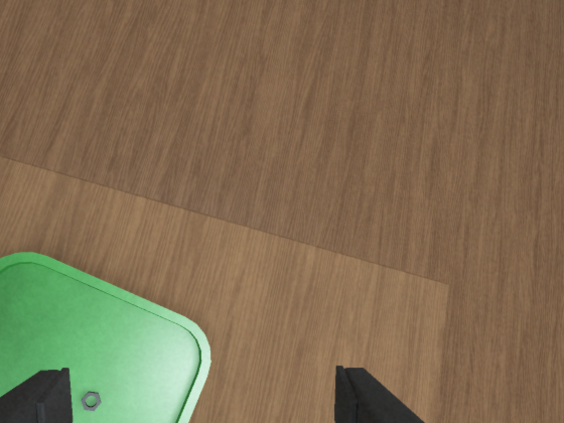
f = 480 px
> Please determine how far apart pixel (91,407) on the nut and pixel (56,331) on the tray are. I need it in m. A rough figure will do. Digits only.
0.06
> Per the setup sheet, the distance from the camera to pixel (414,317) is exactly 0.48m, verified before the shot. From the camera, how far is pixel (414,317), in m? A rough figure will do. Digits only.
0.48
